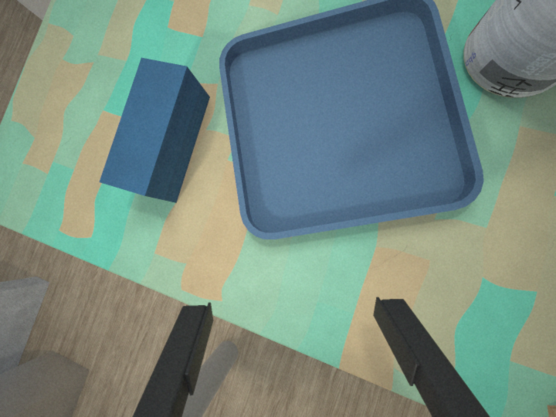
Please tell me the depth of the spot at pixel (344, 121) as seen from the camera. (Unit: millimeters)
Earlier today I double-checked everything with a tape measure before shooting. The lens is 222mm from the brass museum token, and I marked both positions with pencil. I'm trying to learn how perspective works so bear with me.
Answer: 201
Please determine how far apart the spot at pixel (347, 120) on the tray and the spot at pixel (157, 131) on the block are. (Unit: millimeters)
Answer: 152
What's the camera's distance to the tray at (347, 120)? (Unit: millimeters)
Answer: 200
